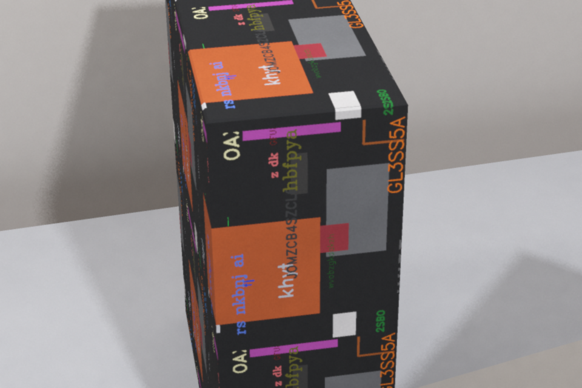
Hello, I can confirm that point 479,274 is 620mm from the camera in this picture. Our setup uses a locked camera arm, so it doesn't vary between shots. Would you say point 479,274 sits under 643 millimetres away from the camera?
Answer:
yes
